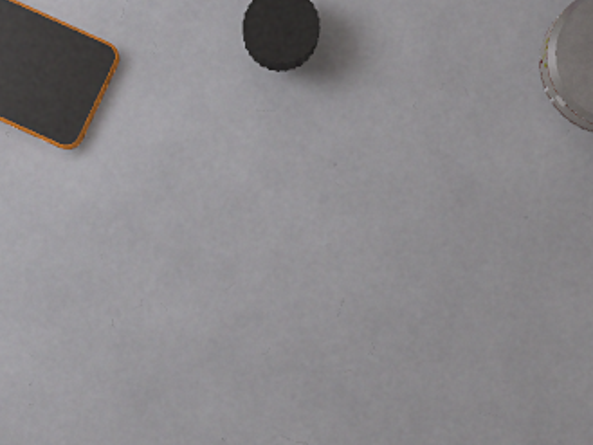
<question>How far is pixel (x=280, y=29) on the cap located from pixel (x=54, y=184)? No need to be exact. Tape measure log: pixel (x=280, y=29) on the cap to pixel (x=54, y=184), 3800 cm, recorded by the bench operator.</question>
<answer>That 3800 cm doesn't fit this picture. I'd estimate 16 cm.</answer>
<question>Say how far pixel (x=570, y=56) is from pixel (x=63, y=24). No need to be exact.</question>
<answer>30 cm</answer>
